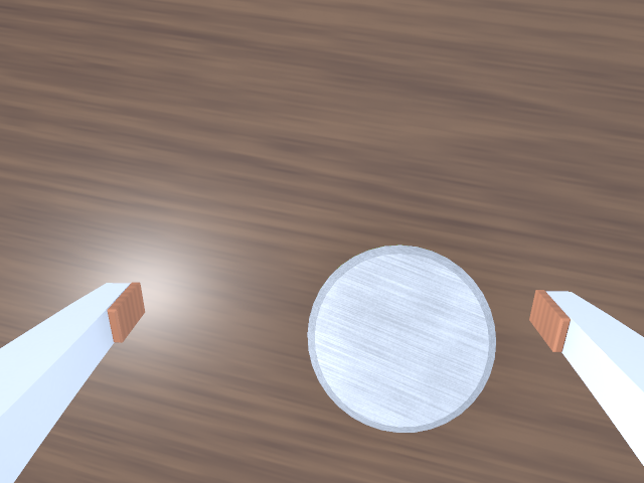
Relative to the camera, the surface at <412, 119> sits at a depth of 238 mm.
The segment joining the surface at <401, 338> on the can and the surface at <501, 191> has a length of 95 mm.
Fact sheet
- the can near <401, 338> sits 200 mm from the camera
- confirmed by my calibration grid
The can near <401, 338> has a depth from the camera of 200 mm.
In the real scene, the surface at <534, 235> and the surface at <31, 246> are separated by 285 mm, point to point.
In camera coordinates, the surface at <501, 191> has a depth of 231 mm.
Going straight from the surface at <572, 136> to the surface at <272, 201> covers 161 mm.
